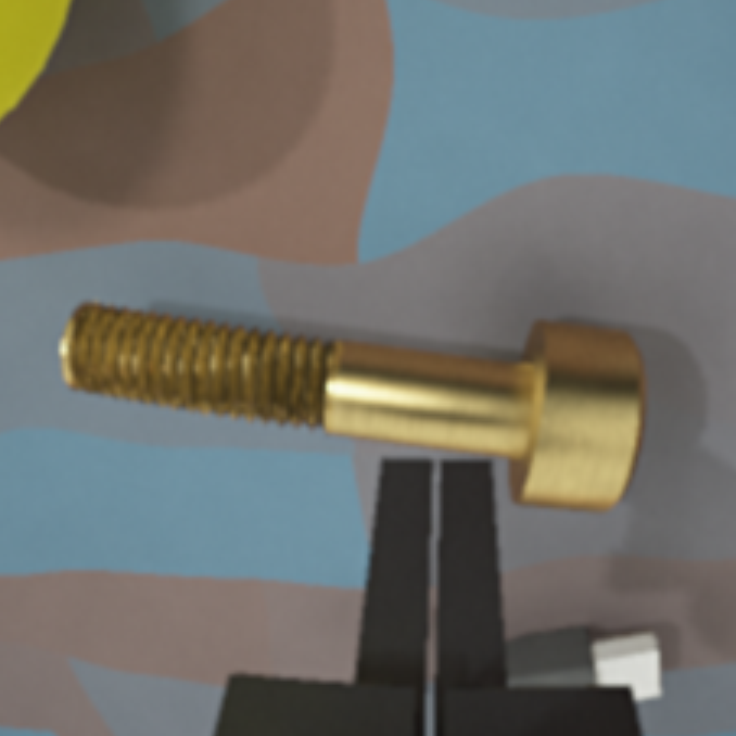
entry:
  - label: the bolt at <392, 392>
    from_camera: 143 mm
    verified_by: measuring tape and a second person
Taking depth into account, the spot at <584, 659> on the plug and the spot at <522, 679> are 17 mm apart.
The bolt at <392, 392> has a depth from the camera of 143 mm.
